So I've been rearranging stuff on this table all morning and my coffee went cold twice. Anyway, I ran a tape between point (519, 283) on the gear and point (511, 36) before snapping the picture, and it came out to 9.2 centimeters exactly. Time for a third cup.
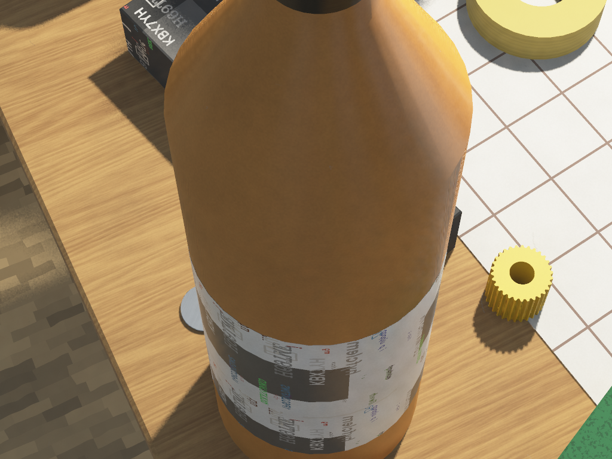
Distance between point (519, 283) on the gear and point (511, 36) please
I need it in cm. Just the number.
9.2
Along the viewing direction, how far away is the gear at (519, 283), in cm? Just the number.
45.7
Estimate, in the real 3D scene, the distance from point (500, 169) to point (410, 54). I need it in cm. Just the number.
21.9
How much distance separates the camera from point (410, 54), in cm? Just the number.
26.4
